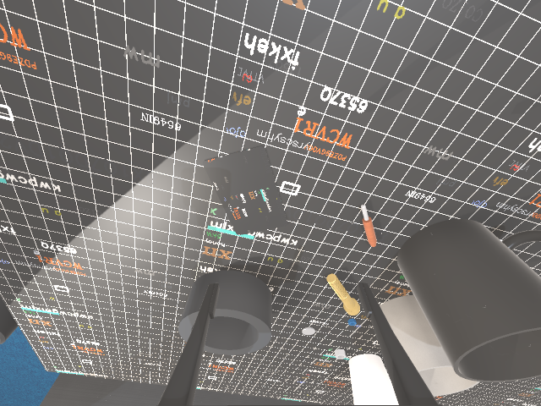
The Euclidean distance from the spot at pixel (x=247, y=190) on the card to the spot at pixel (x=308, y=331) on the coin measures 10.1 in.
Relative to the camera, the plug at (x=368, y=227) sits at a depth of 8.9 in.
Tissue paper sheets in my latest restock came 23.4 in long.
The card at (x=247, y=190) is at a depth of 8.4 in.
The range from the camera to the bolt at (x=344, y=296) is 11 in.
